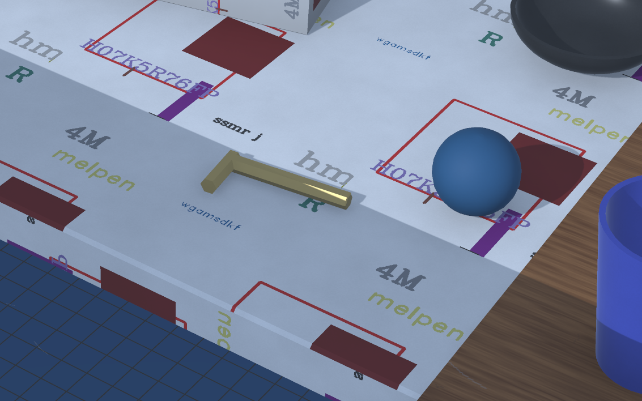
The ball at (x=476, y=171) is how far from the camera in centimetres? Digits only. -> 90.3
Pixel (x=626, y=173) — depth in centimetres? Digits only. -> 96.9
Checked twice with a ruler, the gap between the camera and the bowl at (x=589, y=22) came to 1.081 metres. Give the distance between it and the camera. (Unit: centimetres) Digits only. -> 108.1
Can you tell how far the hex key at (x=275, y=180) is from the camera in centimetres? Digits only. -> 93.9
